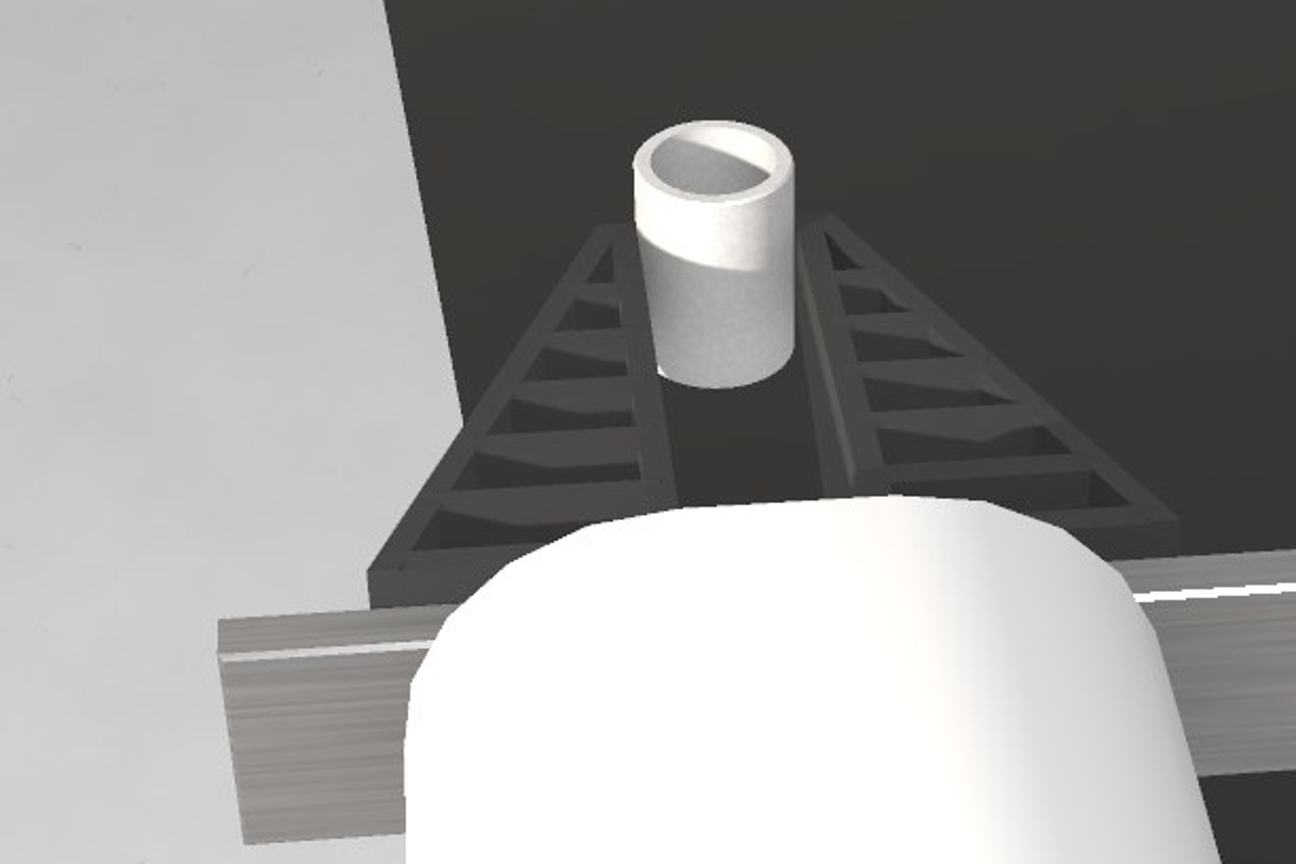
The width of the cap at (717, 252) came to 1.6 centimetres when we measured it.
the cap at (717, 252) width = 1.6 centimetres
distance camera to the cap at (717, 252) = 37.2 centimetres
